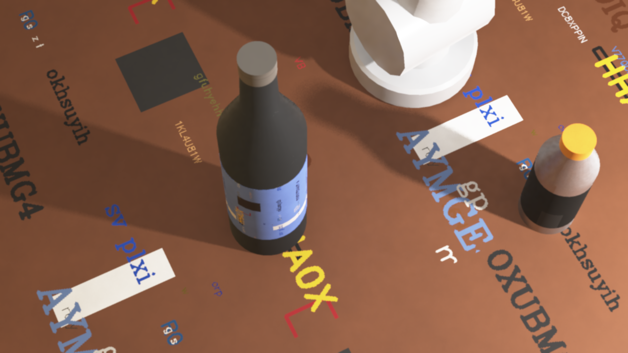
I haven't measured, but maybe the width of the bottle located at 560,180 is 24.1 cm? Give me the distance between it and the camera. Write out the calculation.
Physical span ≈ 5.5 cm
Opposite edges: (532, 164), (588, 192)
Apparent span = √((588 - 532)² + (192 - 164)²) = 63 px
Focal length ≈ 1140 px
Depth = focal length · physical span / apparent span = 1140 · 5.5 / 63 = 99.5 cm
